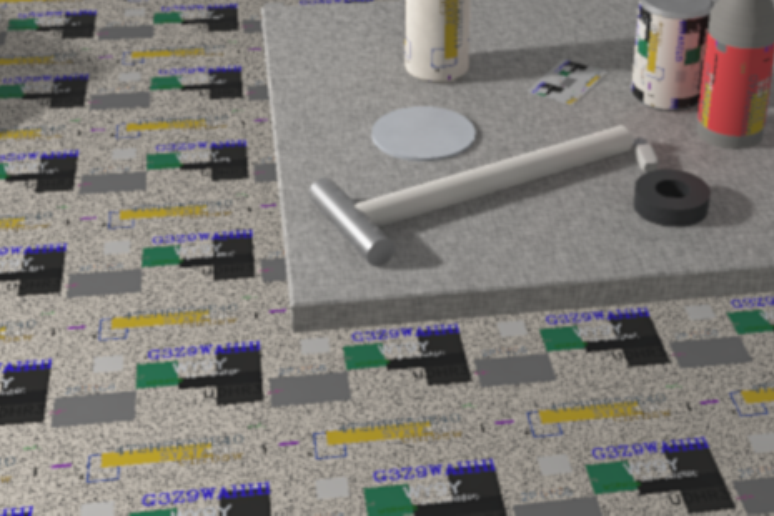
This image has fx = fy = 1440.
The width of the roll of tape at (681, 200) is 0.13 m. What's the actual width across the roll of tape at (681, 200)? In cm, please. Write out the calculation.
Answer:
Real span ≈ 13.0 cm (as stated)
There's nothing to calculate: the width is 13.0 cm.
